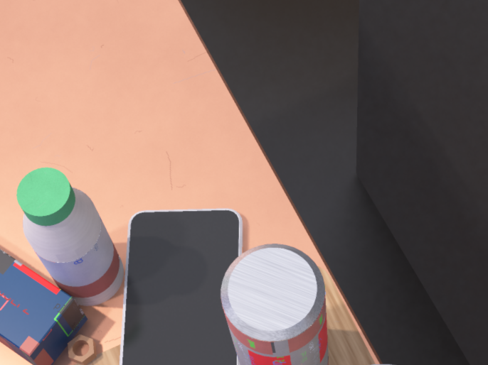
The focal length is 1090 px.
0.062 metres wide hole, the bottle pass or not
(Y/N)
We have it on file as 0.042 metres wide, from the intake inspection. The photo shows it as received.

Y.

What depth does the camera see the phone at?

0.68 metres.

